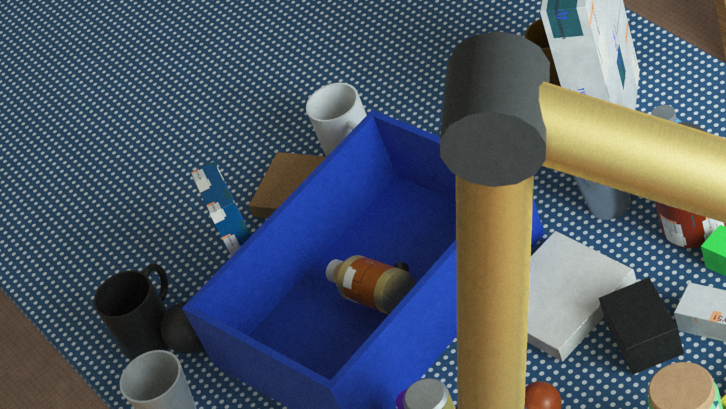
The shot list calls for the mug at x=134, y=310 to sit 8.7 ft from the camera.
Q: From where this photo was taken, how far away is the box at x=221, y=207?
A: ~7.3 ft
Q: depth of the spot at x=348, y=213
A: ~7.7 ft
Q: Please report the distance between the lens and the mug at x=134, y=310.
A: ~7.4 ft
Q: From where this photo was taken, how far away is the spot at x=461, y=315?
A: ~5.3 ft
